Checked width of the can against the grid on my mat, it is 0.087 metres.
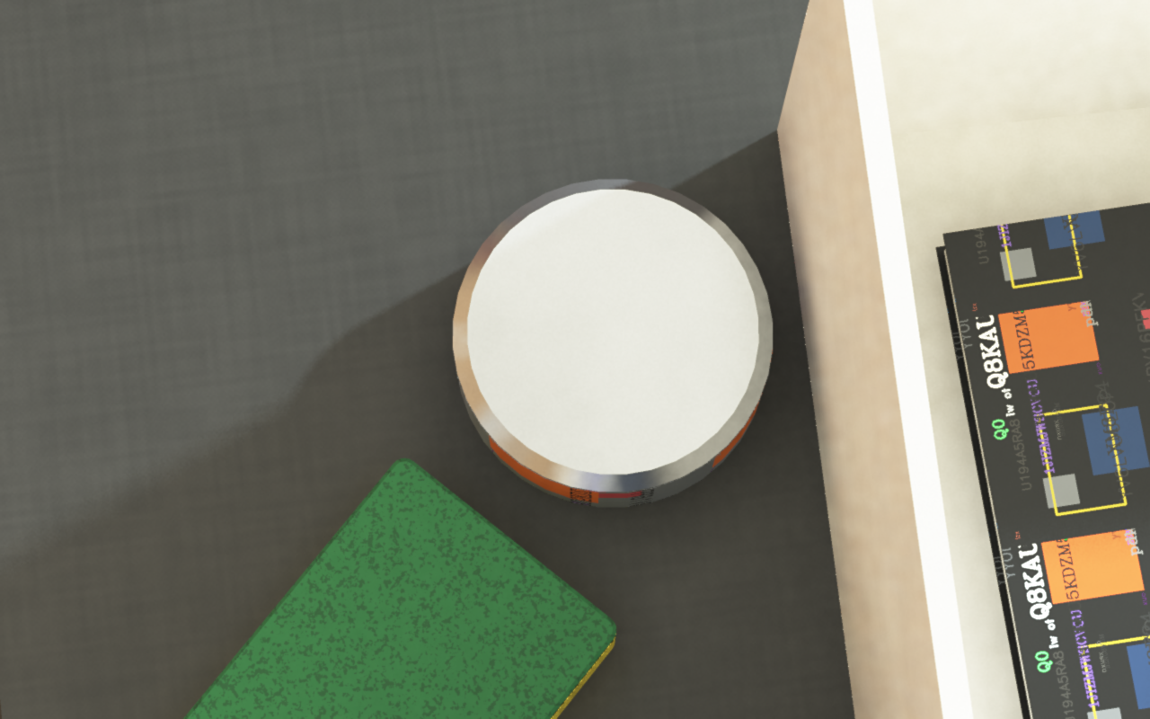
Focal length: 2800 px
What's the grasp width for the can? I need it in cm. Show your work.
Real size ≈ 8.7 cm (as stated)
There's nothing to calculate: the width is 8.7 cm.
